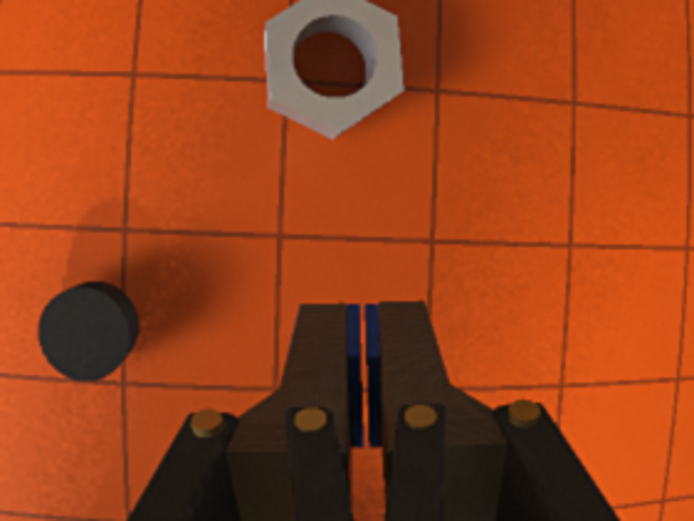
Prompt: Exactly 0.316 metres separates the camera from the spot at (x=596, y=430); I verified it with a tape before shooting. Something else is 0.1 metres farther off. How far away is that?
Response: That would be 0.416 metres.

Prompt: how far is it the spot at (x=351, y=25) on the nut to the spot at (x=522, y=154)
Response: It comes to 0.092 metres.

